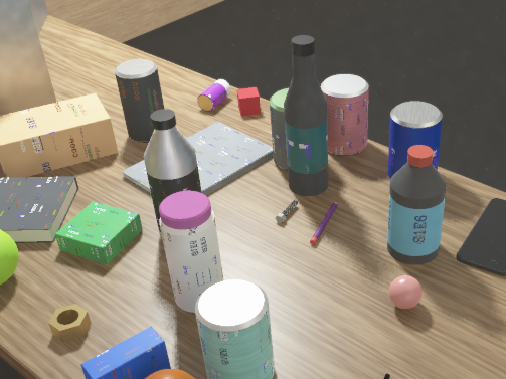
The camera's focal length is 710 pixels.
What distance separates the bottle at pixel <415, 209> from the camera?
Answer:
approx. 86.9 cm
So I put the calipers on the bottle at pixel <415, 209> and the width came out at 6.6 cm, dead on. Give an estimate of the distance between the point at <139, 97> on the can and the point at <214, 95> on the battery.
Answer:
approx. 16.3 cm
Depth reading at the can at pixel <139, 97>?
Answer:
approx. 112.9 cm
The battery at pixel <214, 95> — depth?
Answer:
approx. 125.5 cm
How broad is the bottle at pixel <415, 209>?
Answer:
6.6 cm
